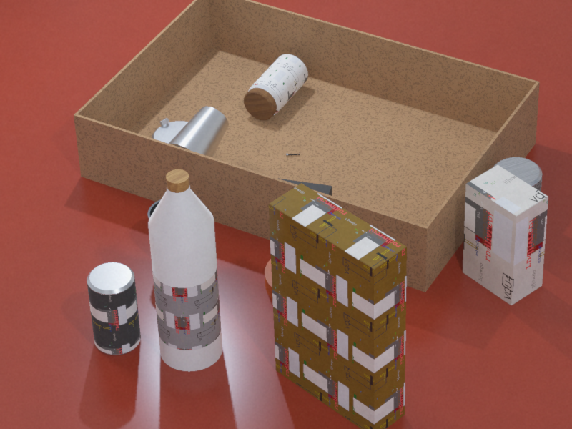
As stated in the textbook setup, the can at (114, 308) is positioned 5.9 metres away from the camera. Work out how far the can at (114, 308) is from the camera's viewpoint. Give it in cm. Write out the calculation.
Distance from the camera = 590.0 cm (from the question)
Answer: 590.0 cm
